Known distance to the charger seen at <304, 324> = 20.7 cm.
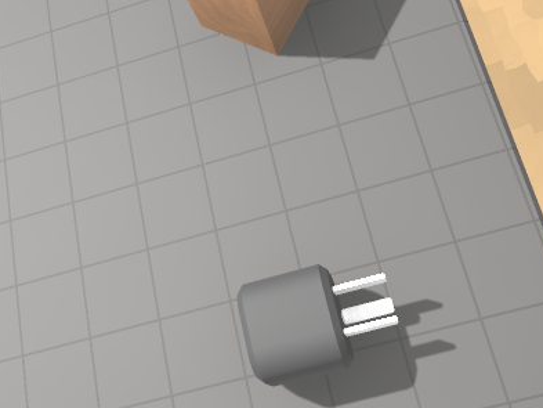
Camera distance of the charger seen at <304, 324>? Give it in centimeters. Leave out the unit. 20.7
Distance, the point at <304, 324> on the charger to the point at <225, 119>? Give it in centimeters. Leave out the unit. 9.1
